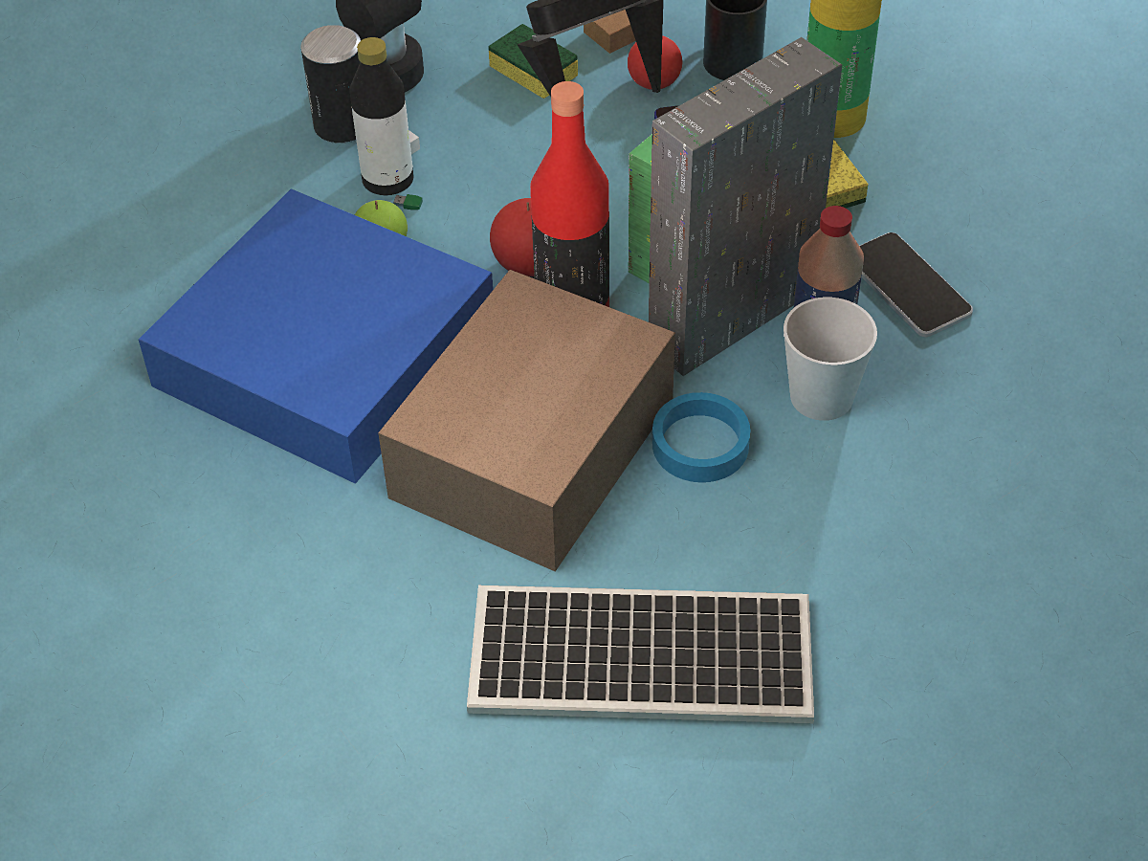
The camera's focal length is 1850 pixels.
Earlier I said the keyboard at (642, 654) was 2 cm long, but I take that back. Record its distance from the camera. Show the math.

Real size ≈ 29.9 cm
Opposite edges: (473, 649), (811, 658)
Size in the image = √((811 - 473)² + (658 - 649)²) = 338 px
Distance = focal length × real size / size in the image = 1850 × 29.9 / 338 = 163.7 cm
